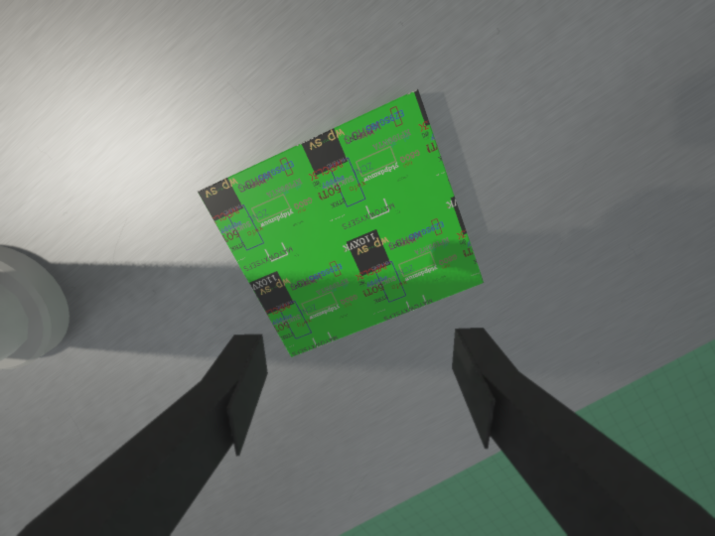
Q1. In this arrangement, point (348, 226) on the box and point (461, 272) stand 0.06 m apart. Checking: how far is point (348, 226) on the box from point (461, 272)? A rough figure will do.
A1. 0.06 m

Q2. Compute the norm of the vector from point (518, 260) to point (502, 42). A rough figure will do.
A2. 0.11 m

